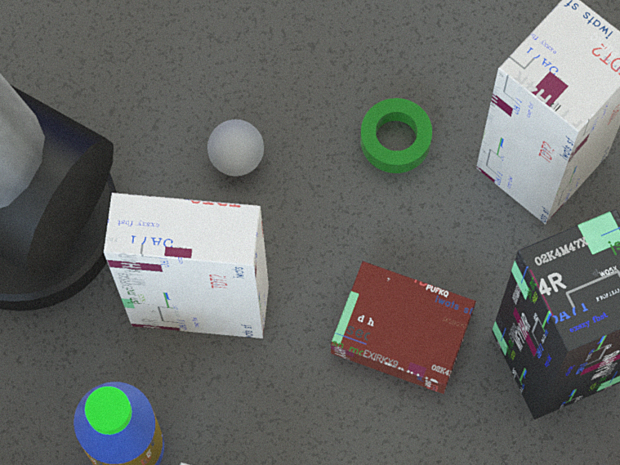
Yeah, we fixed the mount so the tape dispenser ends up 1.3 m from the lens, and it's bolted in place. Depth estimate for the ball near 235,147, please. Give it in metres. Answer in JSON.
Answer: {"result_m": 1.4}
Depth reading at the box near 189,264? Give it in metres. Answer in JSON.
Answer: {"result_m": 1.23}
